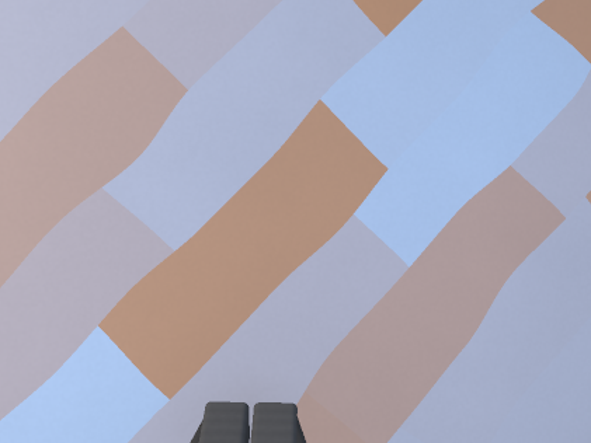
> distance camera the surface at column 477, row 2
124mm
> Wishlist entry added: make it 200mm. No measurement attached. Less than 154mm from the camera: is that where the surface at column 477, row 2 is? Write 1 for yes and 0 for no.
1
